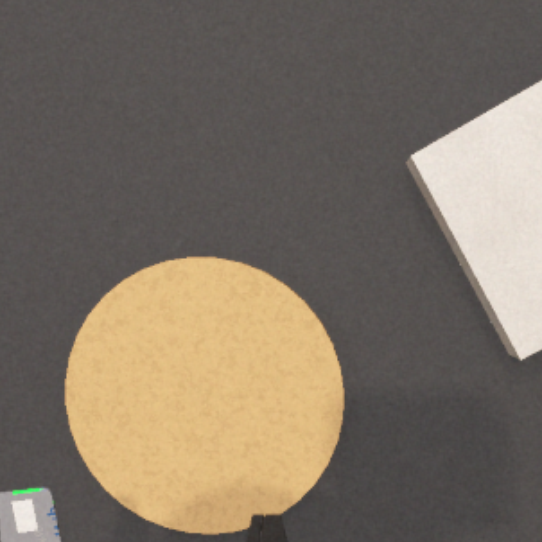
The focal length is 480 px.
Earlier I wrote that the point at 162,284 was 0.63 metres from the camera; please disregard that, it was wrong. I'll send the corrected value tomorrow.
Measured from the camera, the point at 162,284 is 0.16 metres away.
